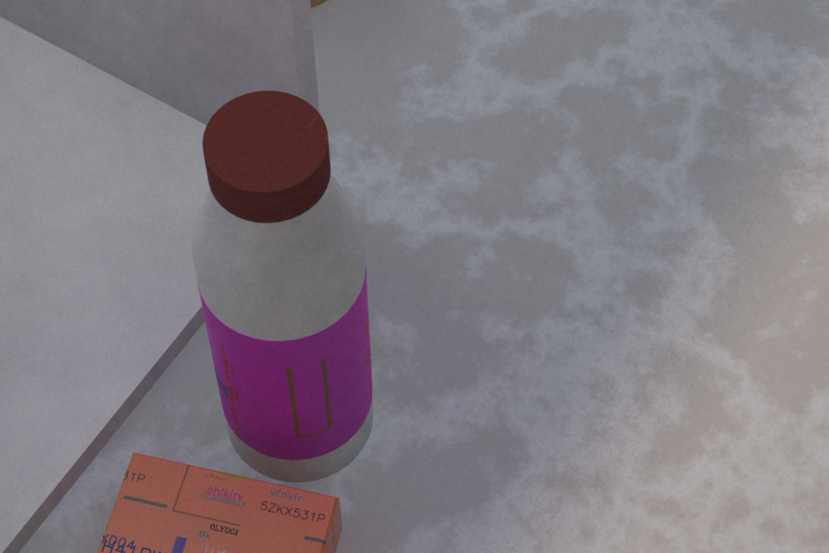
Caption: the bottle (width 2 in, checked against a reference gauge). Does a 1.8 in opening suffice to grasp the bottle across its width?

no

